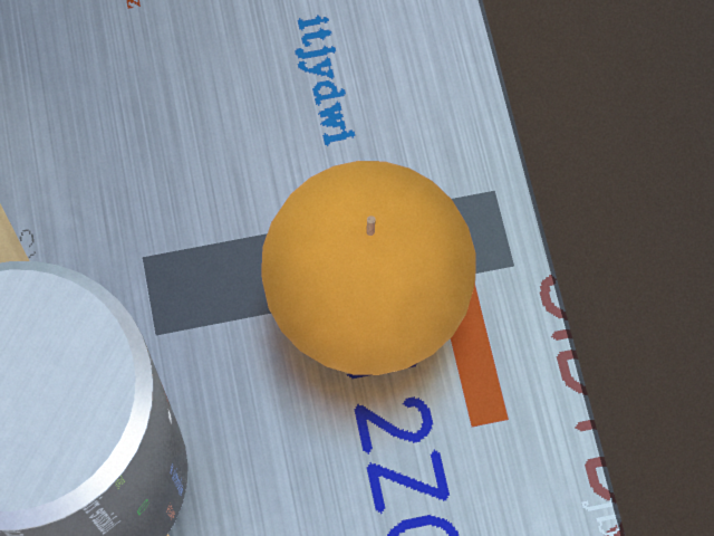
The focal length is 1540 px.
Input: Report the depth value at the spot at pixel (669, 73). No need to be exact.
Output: 83cm
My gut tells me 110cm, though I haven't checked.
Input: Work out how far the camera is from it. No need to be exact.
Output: 83cm
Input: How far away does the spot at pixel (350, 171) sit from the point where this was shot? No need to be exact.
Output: 49cm
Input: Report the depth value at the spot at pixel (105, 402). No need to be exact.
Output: 40cm
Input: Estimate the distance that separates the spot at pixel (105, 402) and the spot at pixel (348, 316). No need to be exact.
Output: 9cm
